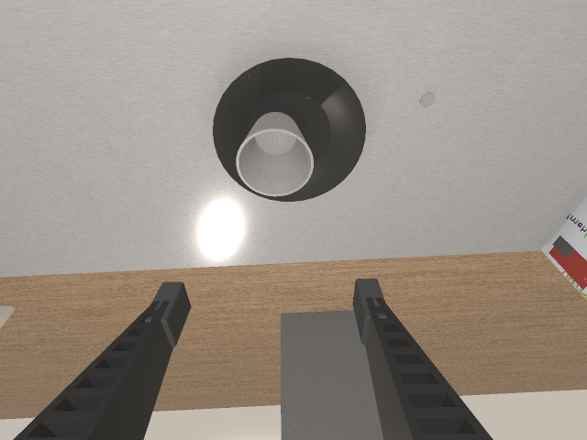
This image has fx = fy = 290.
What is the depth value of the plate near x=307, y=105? 36 cm
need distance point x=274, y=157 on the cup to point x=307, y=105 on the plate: 8 cm
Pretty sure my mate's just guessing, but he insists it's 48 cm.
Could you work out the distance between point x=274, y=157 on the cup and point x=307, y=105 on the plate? 8 cm
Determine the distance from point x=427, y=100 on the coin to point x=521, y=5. 12 cm
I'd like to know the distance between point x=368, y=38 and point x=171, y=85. 24 cm
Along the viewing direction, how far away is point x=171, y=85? 35 cm
